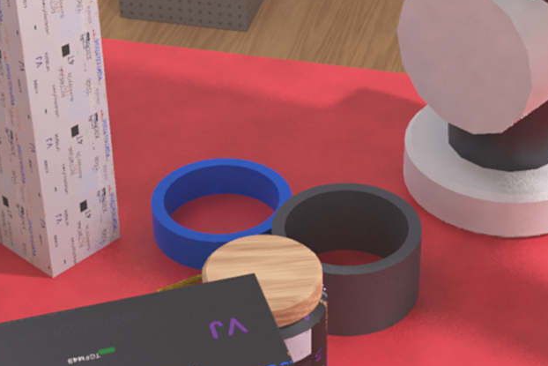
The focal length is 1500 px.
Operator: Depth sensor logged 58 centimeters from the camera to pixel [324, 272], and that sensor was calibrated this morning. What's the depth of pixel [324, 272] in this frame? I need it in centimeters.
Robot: 58 cm
